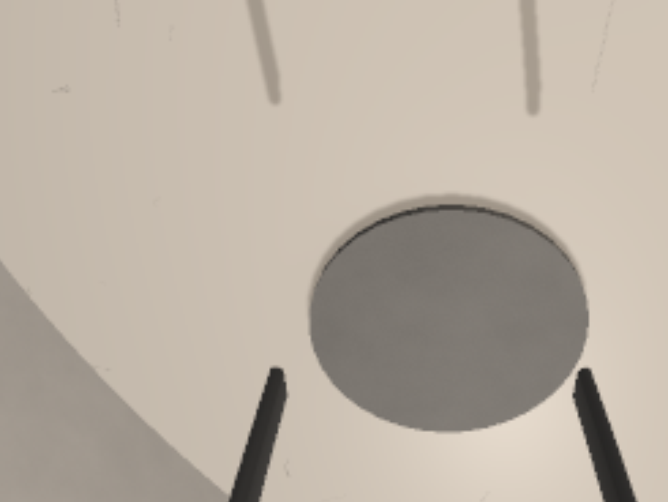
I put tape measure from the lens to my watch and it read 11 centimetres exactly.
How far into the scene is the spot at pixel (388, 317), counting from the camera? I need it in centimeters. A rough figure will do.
20
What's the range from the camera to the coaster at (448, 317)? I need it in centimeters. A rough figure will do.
20
